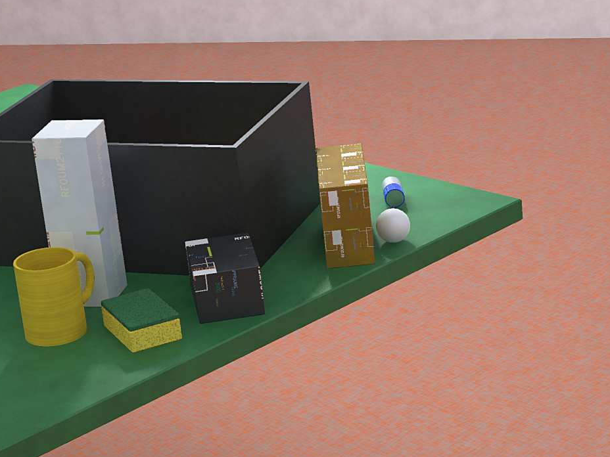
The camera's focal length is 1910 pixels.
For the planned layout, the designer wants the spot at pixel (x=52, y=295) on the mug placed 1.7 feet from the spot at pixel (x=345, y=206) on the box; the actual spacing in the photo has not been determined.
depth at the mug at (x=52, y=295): 7.1 feet
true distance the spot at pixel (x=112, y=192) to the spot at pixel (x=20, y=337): 0.7 feet
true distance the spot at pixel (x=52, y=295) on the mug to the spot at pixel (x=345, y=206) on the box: 1.2 feet
